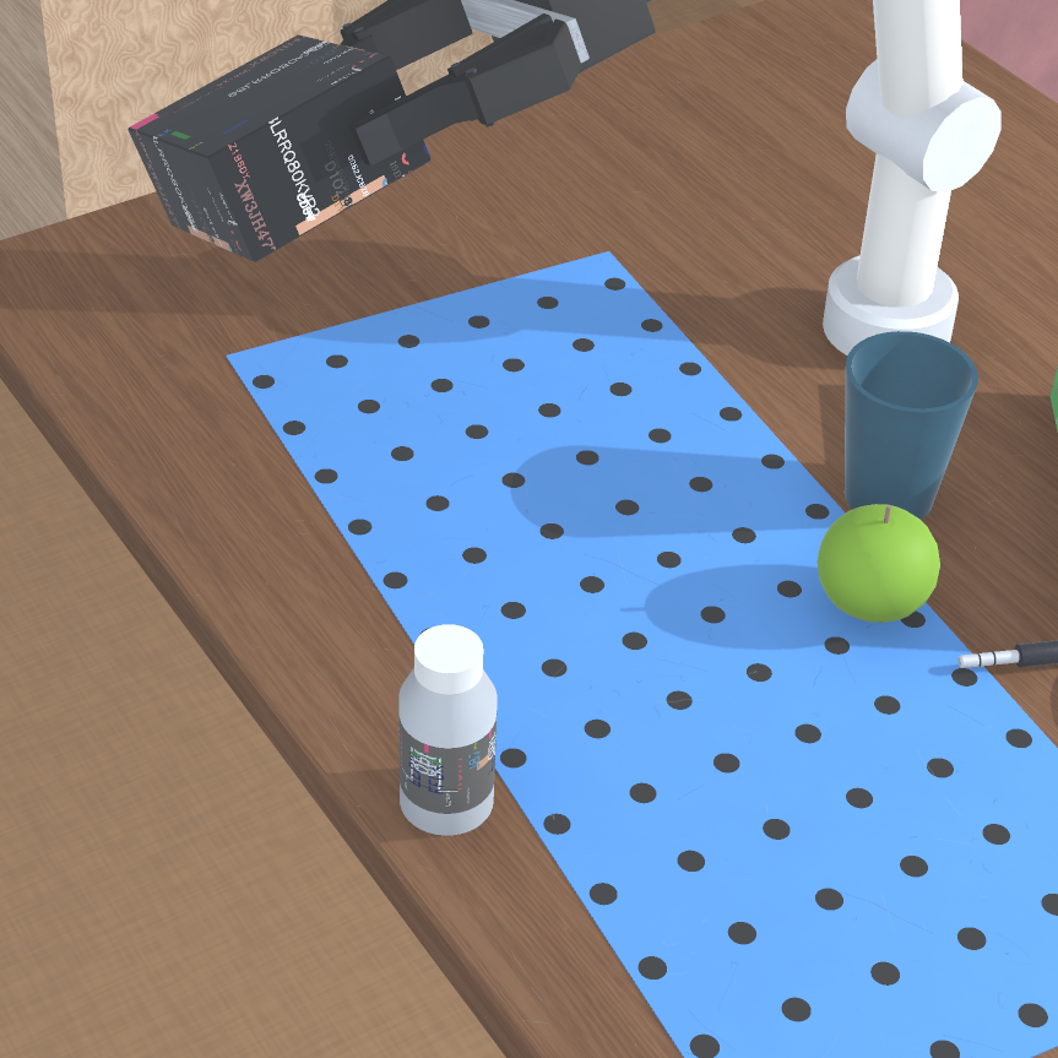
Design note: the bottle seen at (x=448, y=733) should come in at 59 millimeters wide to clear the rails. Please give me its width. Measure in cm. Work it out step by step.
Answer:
Depth ≈ 100.8 cm
Edge pixels: (399, 728), (495, 731)
Size in pixels = √((495 - 399)² + (731 - 728)²) = 96 px
Focal length ≈ 2290 px
Actual size = depth × size in pixels / focal length = 100.8 × 96 / 2290 = 4.2 cm
